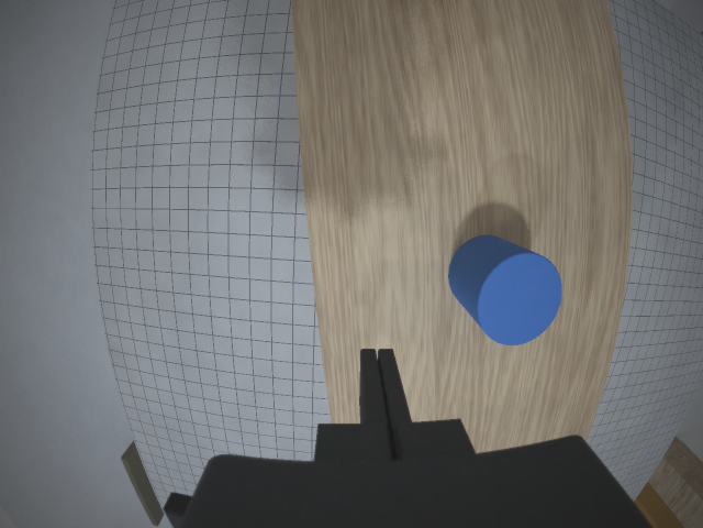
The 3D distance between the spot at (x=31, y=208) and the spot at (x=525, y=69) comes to 183.6 cm.
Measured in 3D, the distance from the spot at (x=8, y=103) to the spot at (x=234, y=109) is 190.9 cm.
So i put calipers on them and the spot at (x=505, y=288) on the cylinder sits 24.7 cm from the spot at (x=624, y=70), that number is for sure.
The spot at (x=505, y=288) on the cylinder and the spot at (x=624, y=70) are 24.7 cm apart.
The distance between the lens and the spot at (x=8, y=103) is 94.8 cm.
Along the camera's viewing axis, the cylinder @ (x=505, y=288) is 18.3 cm out.
